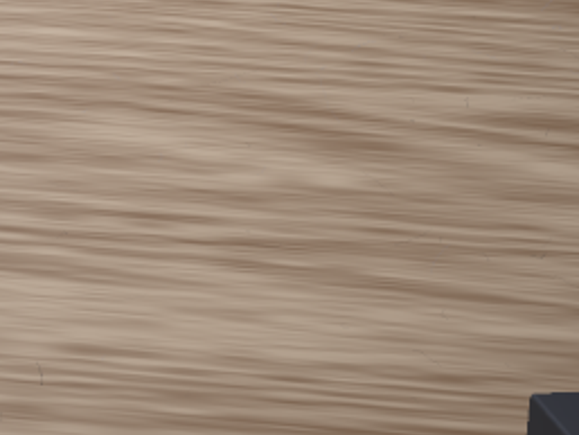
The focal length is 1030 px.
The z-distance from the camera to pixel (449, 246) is 24 cm.
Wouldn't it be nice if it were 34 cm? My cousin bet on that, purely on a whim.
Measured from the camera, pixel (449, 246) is 24 cm away.
